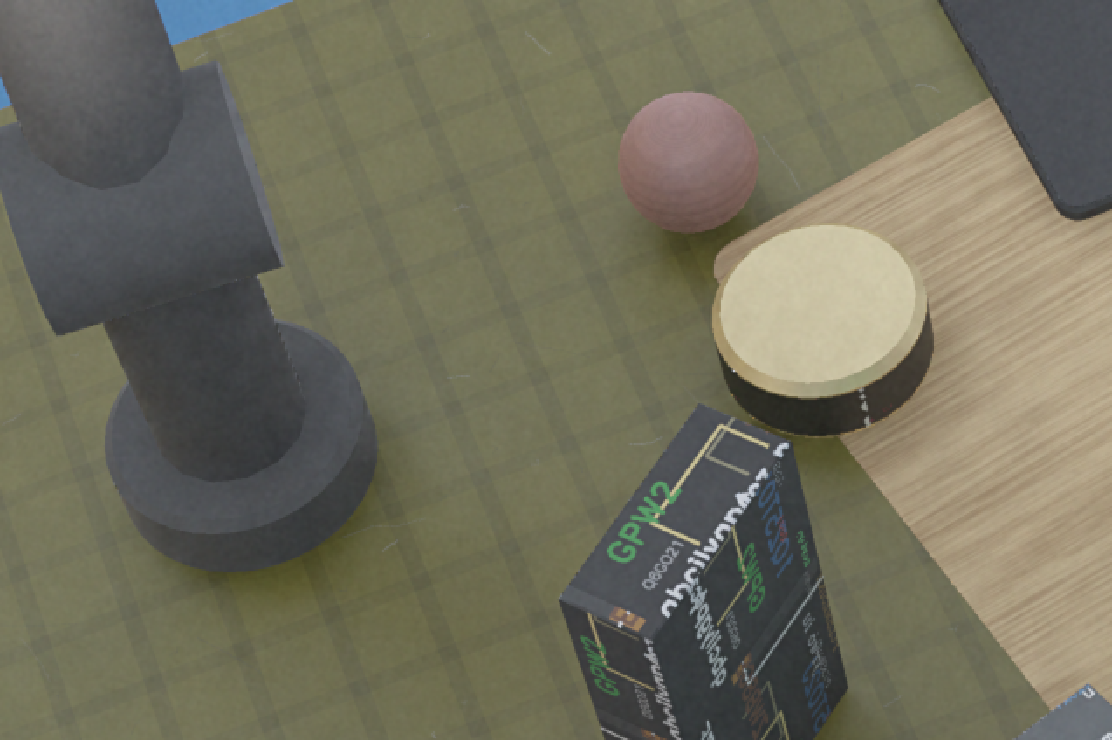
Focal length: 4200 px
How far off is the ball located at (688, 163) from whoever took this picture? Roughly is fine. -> 167 centimeters
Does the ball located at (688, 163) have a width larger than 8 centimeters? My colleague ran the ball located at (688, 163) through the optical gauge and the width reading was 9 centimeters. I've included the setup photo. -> yes
